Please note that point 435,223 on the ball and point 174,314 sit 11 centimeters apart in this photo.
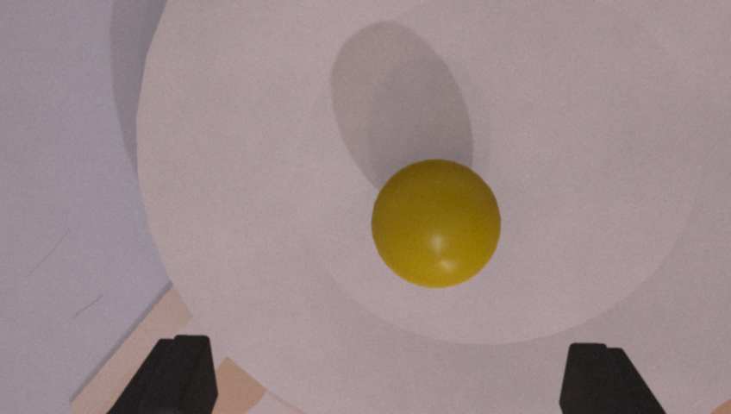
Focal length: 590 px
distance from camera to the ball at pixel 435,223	14 centimeters
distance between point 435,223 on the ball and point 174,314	11 centimeters
